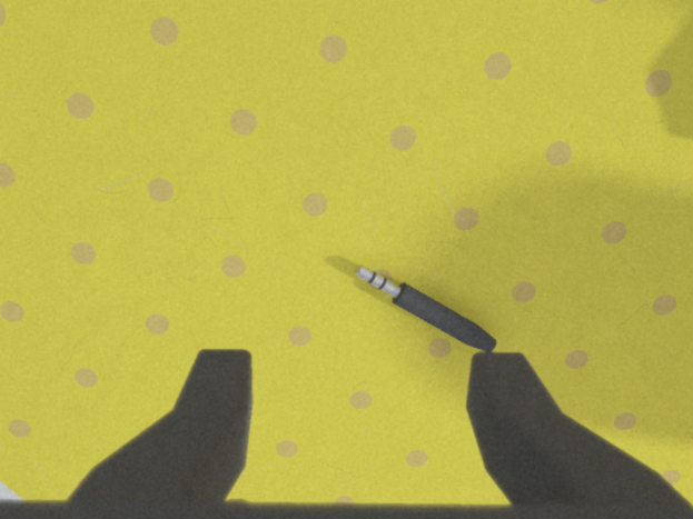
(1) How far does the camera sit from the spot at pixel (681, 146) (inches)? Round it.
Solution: About 8 in.
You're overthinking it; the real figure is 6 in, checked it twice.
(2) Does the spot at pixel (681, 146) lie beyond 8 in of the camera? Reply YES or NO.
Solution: NO.
